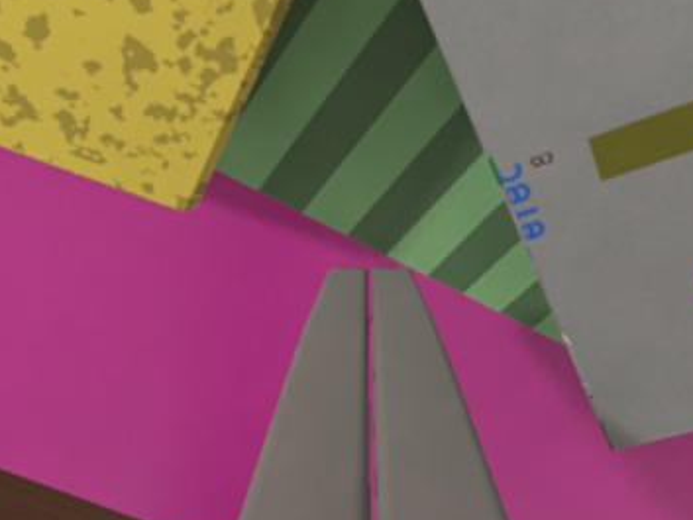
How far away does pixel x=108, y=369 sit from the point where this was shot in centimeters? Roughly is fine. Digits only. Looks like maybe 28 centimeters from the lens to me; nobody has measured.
22

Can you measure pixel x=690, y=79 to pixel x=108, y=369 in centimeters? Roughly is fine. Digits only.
18

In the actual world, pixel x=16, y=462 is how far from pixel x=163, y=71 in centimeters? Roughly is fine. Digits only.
19

